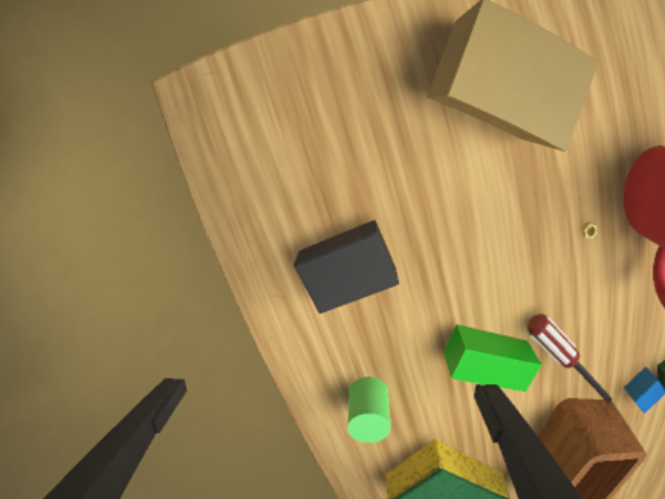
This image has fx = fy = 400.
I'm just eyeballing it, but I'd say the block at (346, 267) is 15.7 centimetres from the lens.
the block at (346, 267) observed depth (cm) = 21.8
